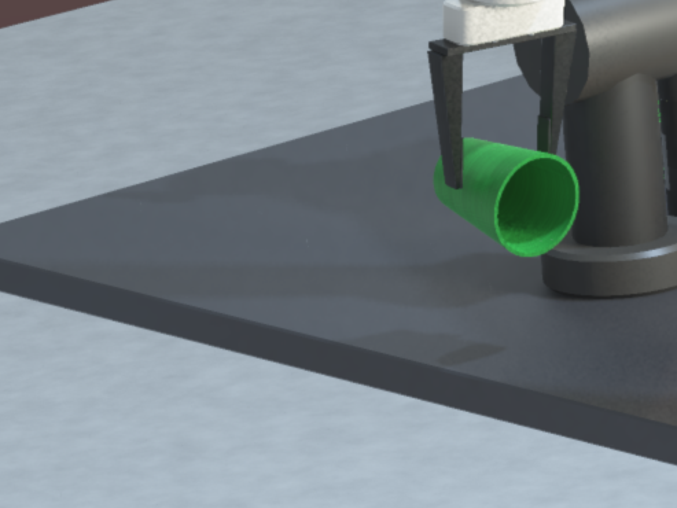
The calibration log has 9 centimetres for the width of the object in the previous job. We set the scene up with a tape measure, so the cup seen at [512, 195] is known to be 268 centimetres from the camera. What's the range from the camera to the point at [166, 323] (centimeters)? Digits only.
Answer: 284
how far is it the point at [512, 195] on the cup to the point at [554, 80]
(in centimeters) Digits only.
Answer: 7
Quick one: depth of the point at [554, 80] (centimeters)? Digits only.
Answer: 265
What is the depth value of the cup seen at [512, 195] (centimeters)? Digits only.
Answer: 268
